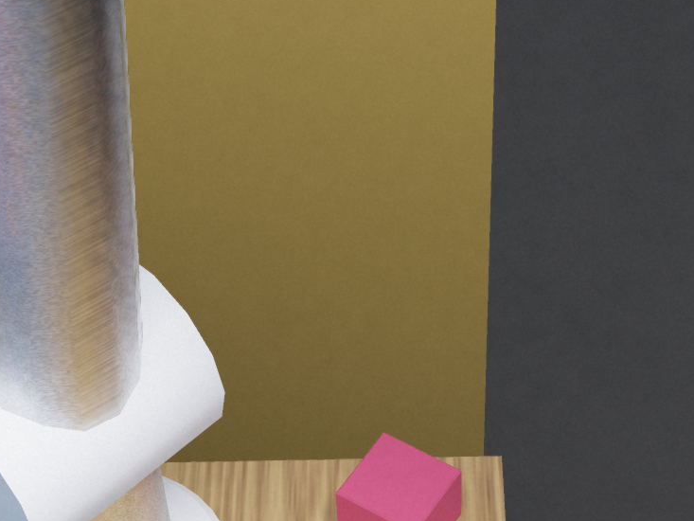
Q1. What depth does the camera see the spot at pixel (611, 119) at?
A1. 91.9 in or so.

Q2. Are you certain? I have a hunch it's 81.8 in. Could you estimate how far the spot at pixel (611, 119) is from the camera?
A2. Maybe 91.9 in.

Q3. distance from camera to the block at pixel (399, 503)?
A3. 34.6 in.

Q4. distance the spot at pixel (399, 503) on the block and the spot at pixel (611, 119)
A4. 59.6 in or so.

